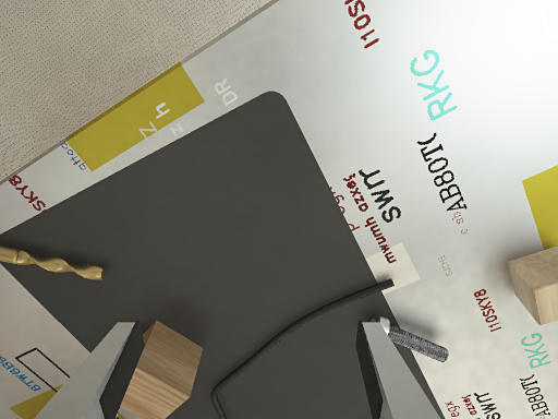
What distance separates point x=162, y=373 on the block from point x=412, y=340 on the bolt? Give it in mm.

161 mm

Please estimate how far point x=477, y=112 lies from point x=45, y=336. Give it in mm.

314 mm

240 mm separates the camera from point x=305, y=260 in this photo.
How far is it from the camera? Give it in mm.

240 mm

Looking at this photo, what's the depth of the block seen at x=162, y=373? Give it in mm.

241 mm

